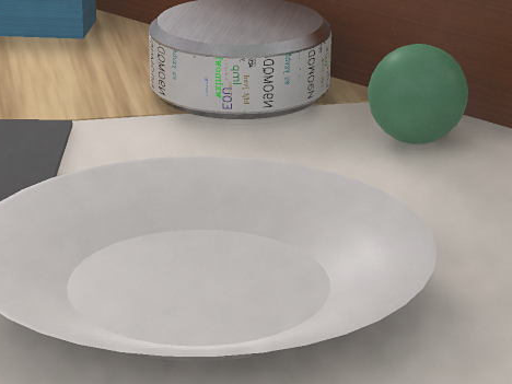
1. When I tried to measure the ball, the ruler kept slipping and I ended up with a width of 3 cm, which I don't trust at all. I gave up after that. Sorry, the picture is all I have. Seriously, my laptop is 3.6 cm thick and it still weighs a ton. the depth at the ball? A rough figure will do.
Approximately 65 cm.
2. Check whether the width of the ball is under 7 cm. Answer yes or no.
yes
